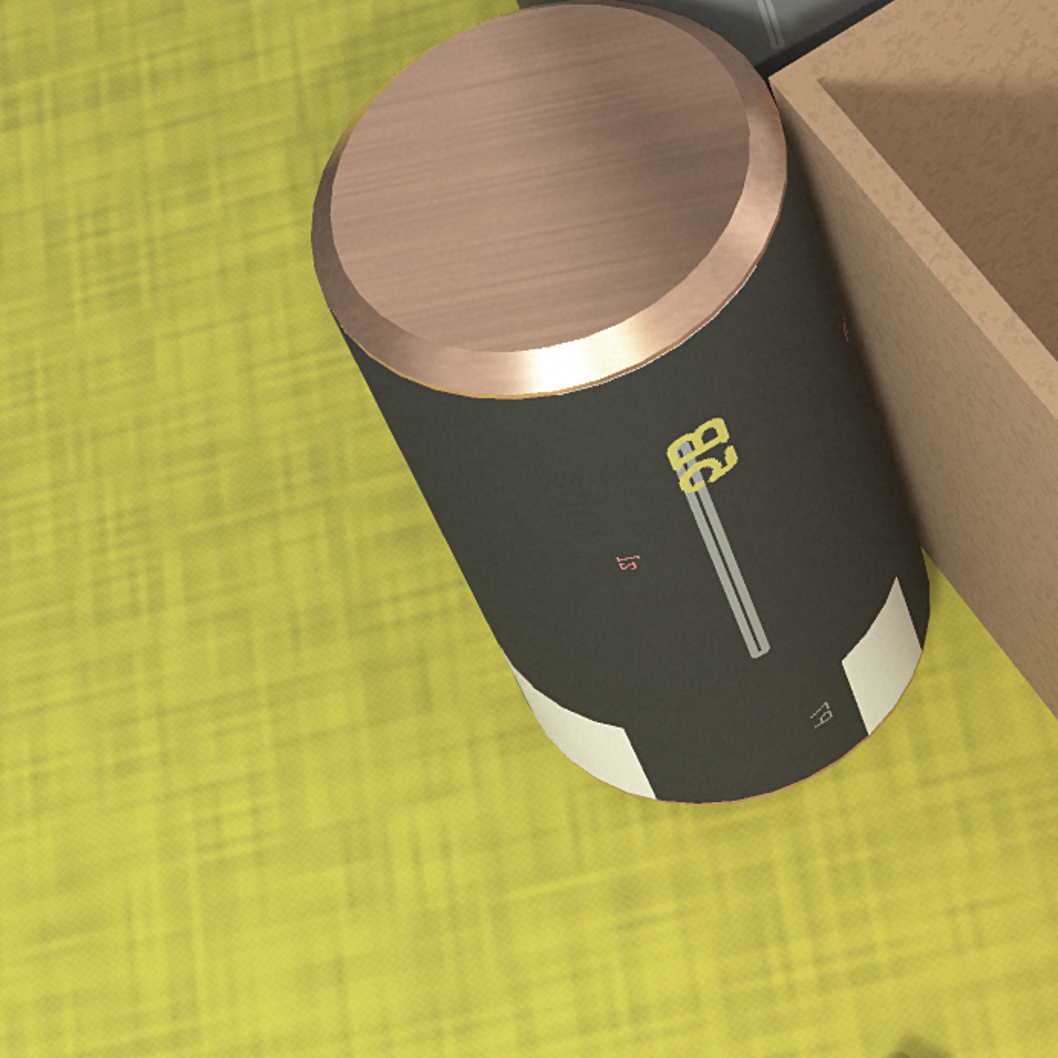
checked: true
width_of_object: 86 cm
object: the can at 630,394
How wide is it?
That 86 cm doesn't fit this picture. I'd estimate 6.4 cm.
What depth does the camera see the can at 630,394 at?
That's 51.8 cm.
